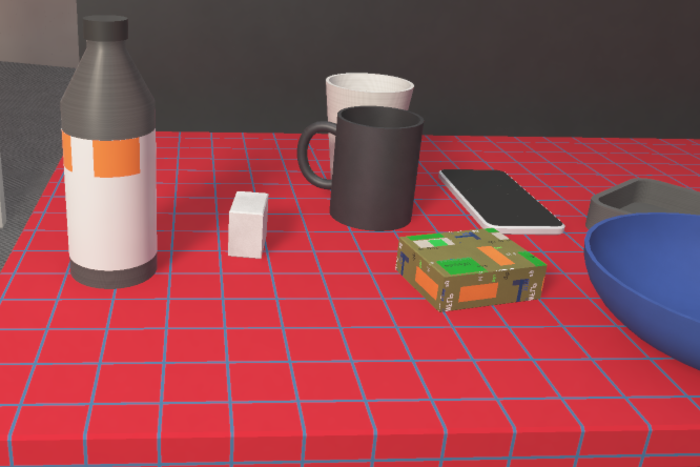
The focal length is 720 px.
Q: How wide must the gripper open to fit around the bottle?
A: 0.062m
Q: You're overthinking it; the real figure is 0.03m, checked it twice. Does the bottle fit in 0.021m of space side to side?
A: no
